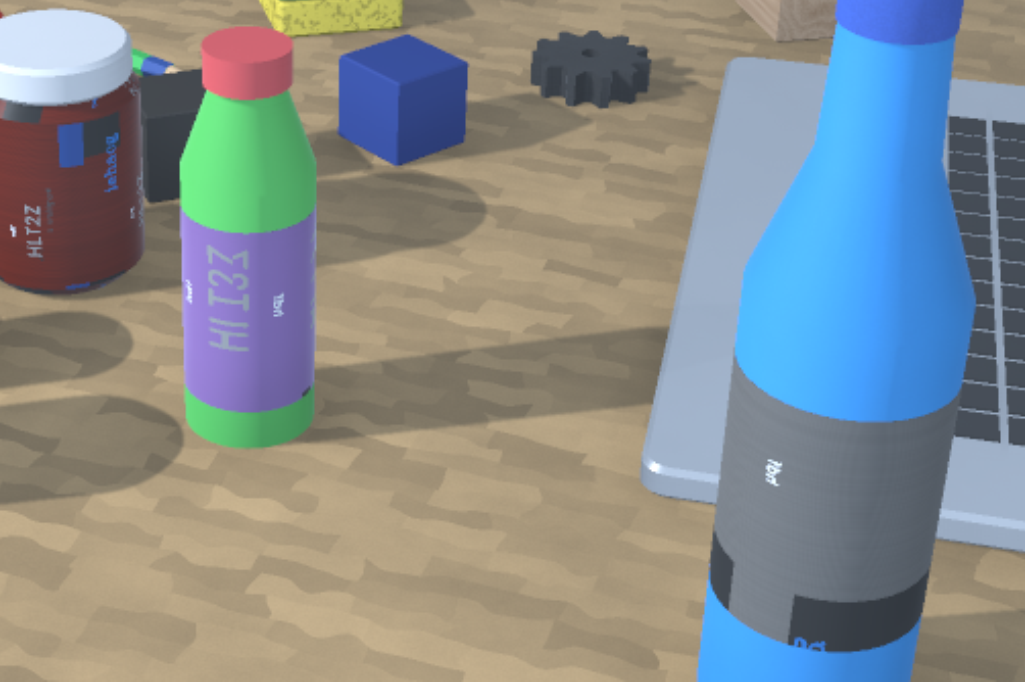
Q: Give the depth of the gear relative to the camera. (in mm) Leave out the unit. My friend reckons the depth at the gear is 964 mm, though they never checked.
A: 989
